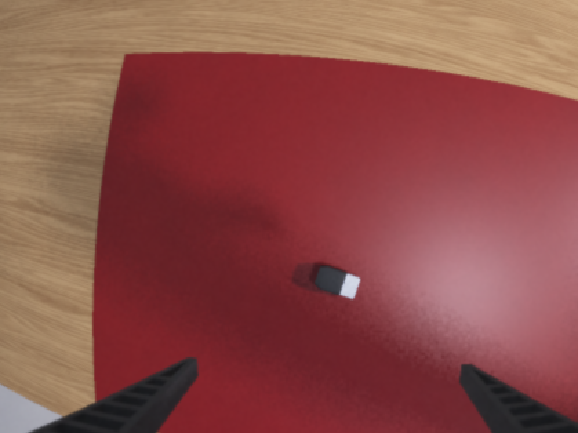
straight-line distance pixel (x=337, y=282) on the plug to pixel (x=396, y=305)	7 cm
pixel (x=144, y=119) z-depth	43 cm
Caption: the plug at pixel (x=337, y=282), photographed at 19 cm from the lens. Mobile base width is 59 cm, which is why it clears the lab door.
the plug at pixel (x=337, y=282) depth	19 cm
